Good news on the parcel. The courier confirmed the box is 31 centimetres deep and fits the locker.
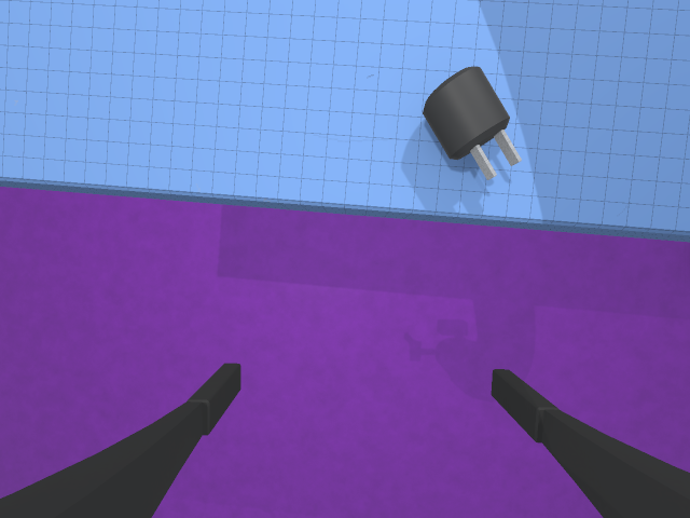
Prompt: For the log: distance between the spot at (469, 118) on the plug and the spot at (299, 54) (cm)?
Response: 9.8

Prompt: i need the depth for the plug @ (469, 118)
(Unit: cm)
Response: 11.6

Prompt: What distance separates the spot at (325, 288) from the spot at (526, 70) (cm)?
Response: 92.1

